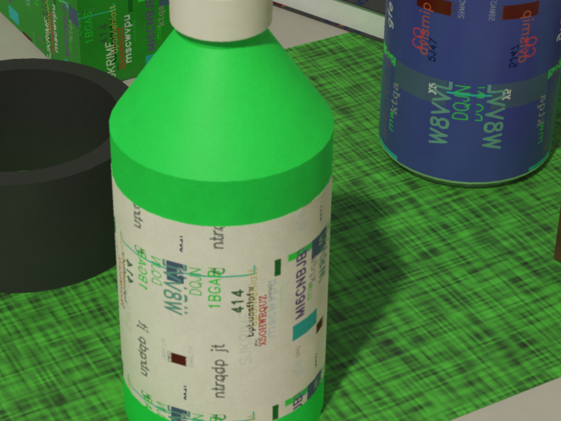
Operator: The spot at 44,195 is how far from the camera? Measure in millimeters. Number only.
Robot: 561
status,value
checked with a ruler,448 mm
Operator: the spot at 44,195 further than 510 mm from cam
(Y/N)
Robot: N.
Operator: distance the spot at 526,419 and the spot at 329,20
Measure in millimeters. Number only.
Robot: 235
